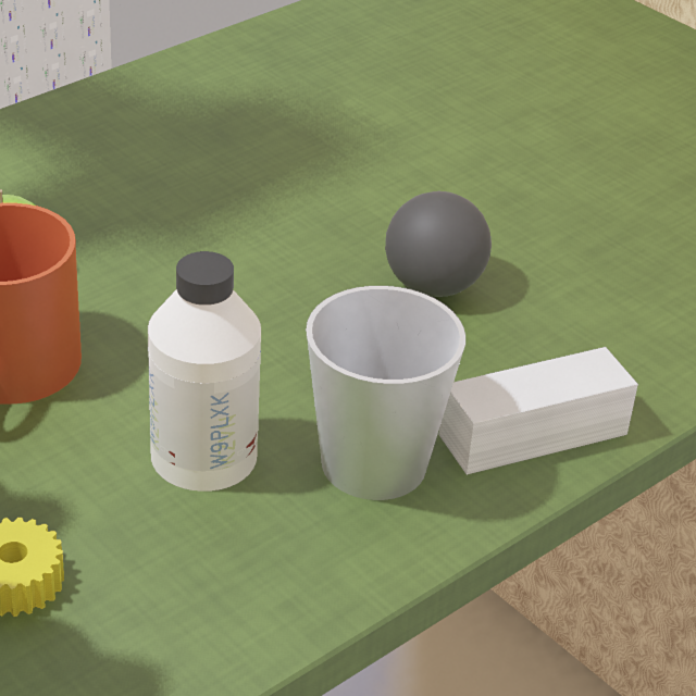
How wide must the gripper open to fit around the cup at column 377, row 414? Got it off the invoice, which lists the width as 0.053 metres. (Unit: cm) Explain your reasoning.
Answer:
True size = 5.3 cm (given)
No estimate is needed, so the answer is 5.3 cm.
